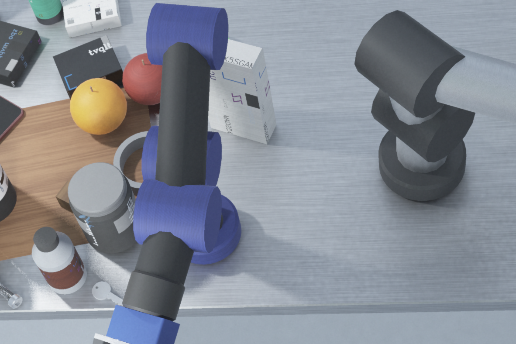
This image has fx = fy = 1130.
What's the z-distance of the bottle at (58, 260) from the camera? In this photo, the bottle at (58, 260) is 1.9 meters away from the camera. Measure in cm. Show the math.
Depth = 190.0 cm (as stated)
So the depth is 190.0 cm.
